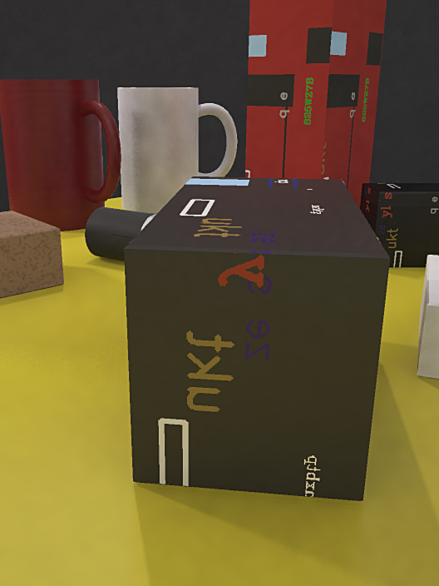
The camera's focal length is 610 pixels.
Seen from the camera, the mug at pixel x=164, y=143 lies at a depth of 526 millimetres.
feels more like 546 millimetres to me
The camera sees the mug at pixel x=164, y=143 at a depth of 526 millimetres.
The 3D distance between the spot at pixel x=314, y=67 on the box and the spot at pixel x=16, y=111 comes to 218 millimetres.
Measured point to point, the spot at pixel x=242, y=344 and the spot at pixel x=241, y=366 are 6 millimetres apart.
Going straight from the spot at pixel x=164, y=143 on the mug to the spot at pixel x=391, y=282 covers 252 millimetres.
